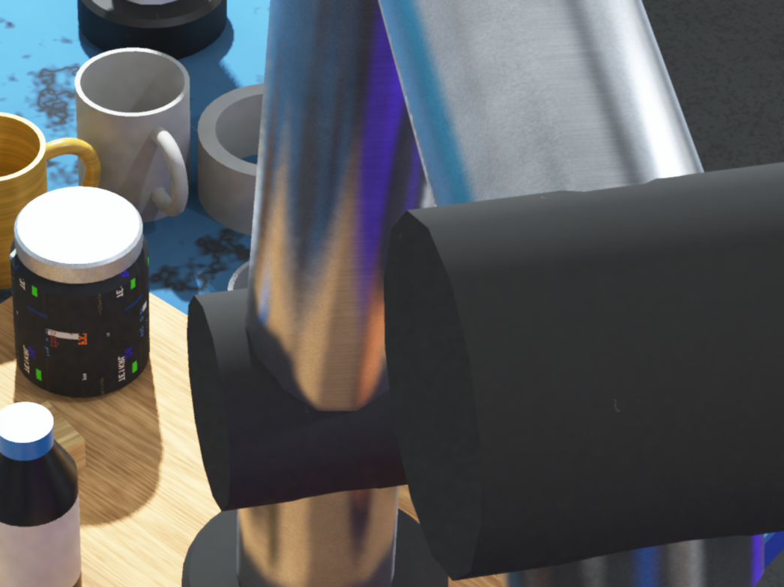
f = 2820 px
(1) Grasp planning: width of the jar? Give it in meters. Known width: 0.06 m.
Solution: From what you told me, 0.06 m.
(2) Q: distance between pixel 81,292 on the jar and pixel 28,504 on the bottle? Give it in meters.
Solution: Straight line: 0.13 m.
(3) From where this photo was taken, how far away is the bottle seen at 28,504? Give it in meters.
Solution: It's 1.12 m away.
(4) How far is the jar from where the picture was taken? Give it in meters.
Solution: 1.22 m.
